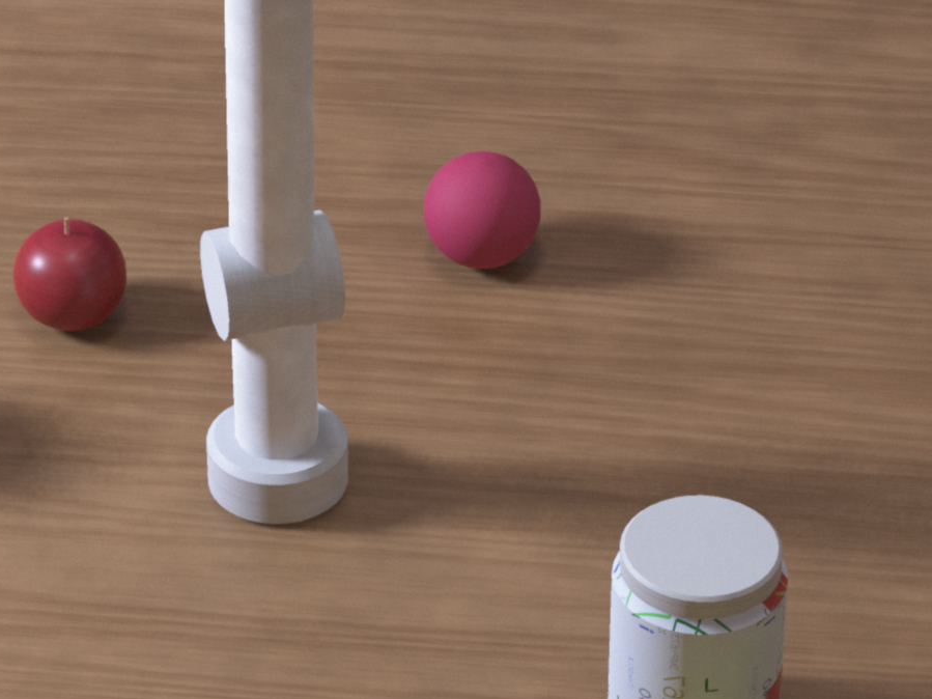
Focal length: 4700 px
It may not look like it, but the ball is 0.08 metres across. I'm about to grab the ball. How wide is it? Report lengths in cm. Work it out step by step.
Physical span = 8.0 cm (given)
Answer: 8.0 cm
